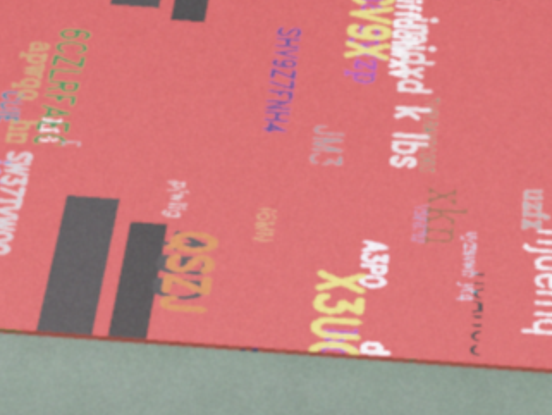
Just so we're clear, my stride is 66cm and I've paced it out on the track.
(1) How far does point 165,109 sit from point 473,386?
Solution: Roughly 9cm.
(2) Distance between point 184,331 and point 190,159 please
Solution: Roughly 5.3cm.
